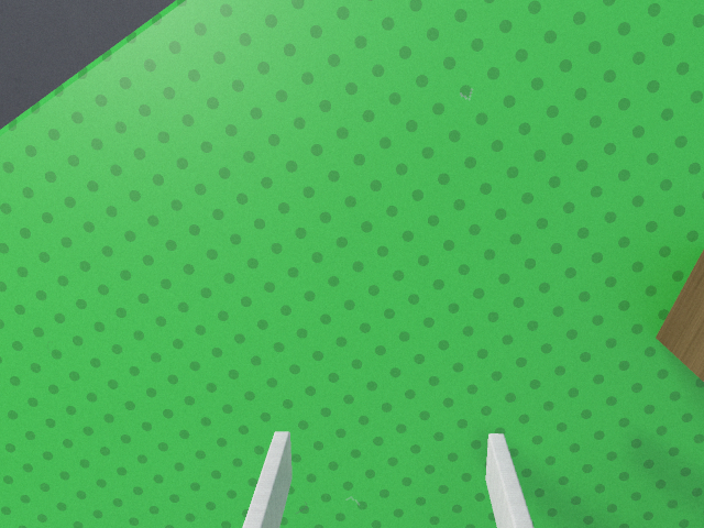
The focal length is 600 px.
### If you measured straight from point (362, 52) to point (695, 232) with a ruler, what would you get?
10.5 centimetres

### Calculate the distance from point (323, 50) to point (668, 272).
11.5 centimetres

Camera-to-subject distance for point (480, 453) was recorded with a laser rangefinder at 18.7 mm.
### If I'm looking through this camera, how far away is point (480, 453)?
Roughly 18.7 centimetres. The 18.7 mm figure must have the wrong number or unit.

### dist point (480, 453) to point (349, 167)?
9.8 centimetres

